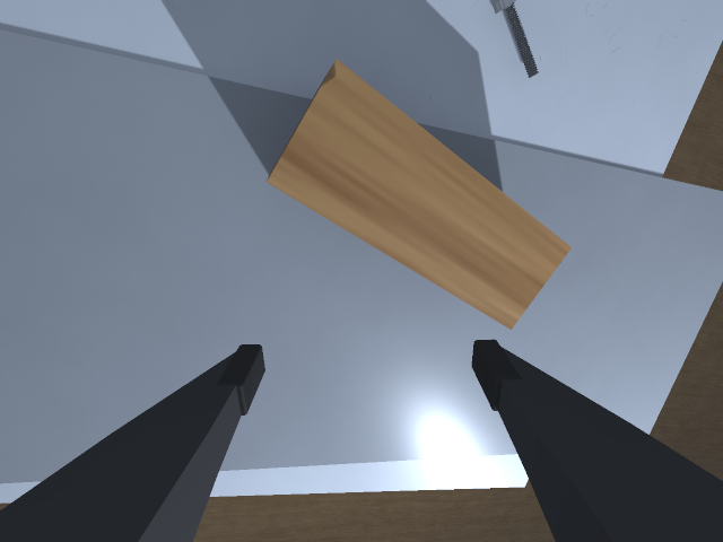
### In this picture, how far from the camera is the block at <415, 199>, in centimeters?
about 13 cm

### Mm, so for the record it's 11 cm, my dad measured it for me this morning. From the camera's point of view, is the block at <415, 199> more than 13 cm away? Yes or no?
no

